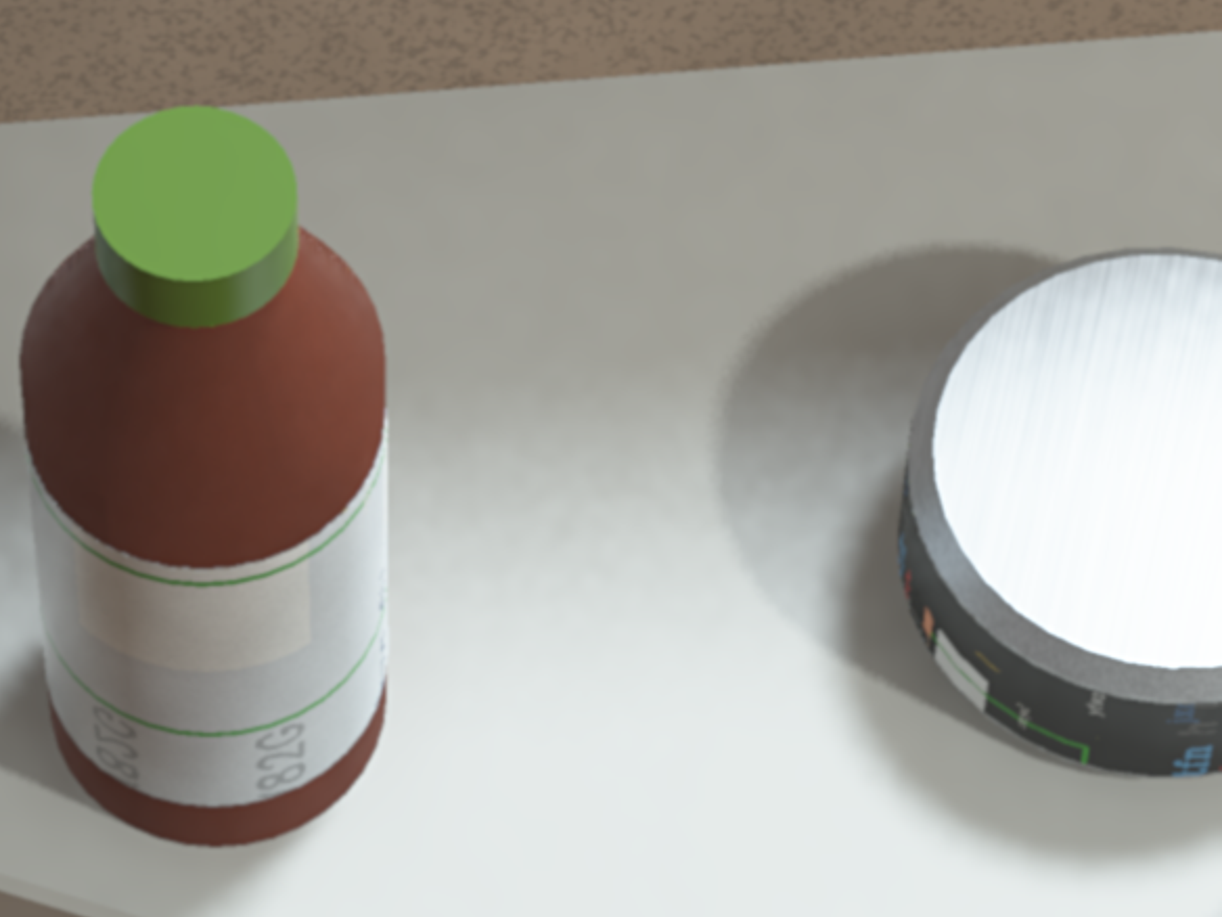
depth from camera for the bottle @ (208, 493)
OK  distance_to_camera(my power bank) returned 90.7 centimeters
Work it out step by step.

Real size ~ 5.5 cm
Edge pixels: (28, 477), (386, 477)
Size in pixels = 386 - 28 = 358 px
Focal length ~ 7090 px
Depth = focal length * real size / size in pixels = 7090 * 5.5 / 358 = 108.9 cm
